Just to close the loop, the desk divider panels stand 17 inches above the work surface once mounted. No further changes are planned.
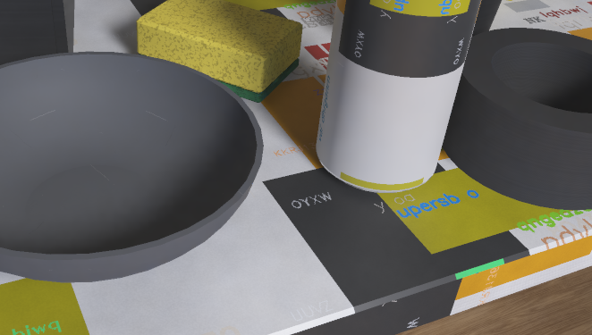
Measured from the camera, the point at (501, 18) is 23 inches away.
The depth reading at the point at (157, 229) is 13 inches.
